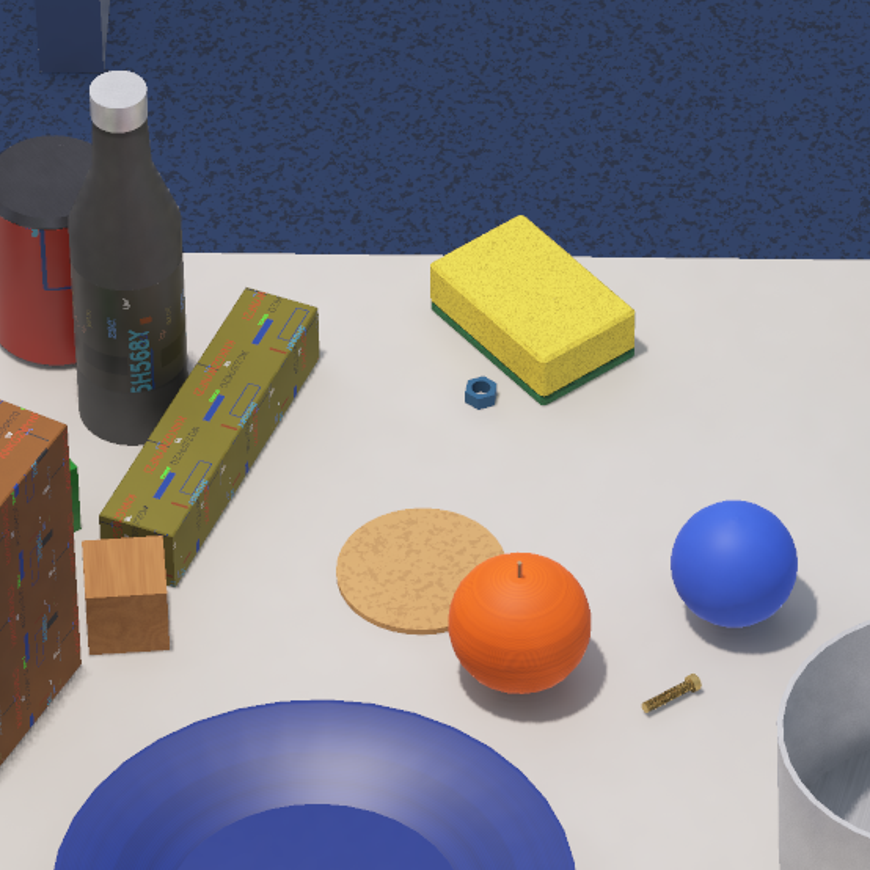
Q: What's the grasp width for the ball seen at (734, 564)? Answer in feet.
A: The ball seen at (734, 564): about 0.2 feet.
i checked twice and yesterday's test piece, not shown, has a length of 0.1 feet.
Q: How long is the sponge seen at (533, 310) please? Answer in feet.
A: My estimate is 0.4 feet.
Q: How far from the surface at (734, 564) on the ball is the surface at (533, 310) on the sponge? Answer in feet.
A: Somewhere around 0.8 feet.
